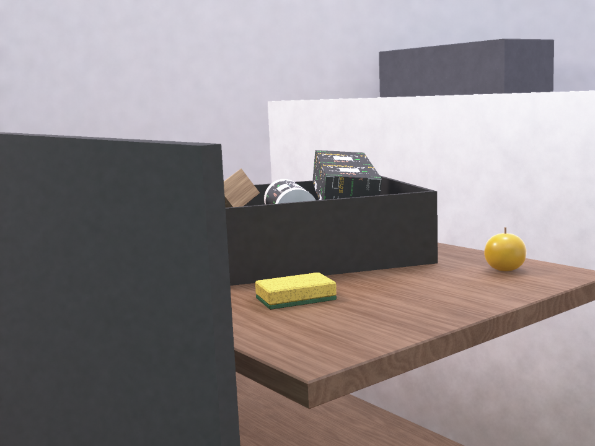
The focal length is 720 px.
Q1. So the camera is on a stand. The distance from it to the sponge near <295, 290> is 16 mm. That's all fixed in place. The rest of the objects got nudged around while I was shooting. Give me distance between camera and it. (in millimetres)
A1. That 16 mm doesn't fit this picture. I'd estimate 977 mm.

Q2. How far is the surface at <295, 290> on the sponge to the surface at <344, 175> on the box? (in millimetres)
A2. Approx. 273 mm

